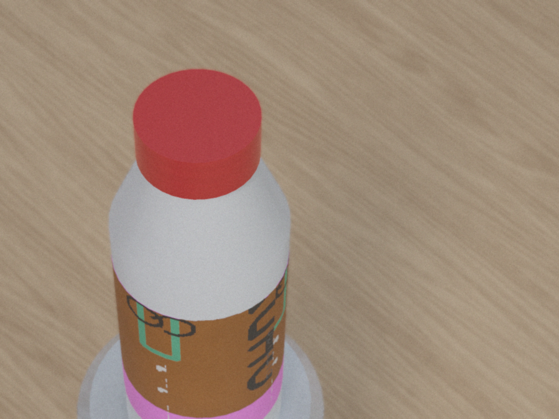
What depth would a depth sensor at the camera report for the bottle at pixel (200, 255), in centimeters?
35 cm

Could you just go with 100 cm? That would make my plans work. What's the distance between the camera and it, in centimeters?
35 cm

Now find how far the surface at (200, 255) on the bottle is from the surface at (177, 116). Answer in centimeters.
3.5 cm

